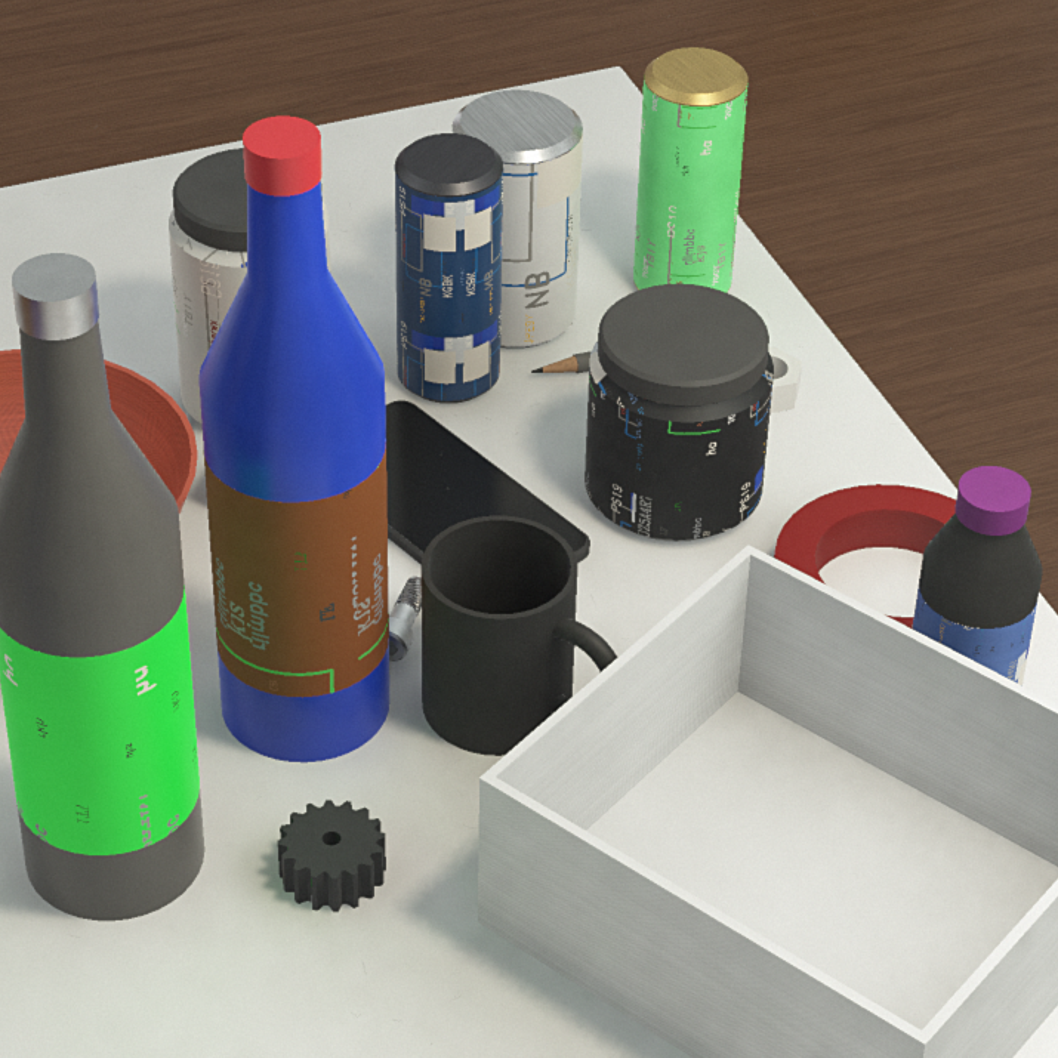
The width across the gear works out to 44 millimetres.
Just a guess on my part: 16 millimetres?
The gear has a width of 44 millimetres.
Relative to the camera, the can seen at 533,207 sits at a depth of 1427 millimetres.
